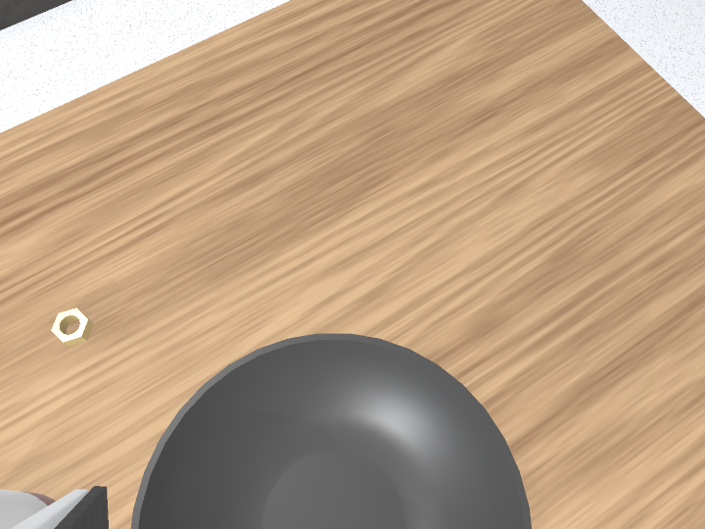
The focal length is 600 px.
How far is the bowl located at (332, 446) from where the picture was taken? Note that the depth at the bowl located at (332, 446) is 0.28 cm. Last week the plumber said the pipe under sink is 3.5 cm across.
That 0.28 cm doesn't fit this picture. I'd estimate 28.7 cm.
